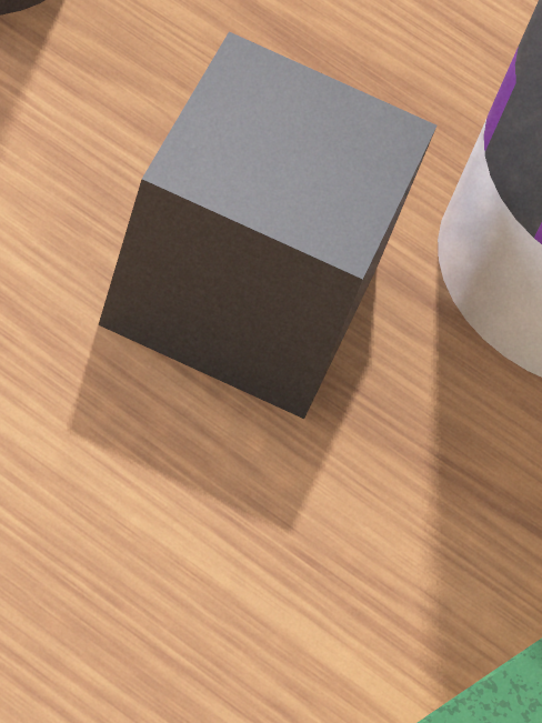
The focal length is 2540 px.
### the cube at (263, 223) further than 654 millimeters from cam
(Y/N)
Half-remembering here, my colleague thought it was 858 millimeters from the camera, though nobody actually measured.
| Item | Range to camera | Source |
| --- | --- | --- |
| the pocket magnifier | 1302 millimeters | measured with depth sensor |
N.

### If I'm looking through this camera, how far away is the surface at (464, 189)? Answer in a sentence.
The distance between the lens and the surface at (464, 189) is 621 millimeters.

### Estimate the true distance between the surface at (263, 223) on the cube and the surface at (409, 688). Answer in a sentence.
Going straight from the surface at (263, 223) on the cube to the surface at (409, 688) covers 107 millimeters.

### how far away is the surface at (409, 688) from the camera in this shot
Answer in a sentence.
The distance between the lens and the surface at (409, 688) is 560 millimeters.

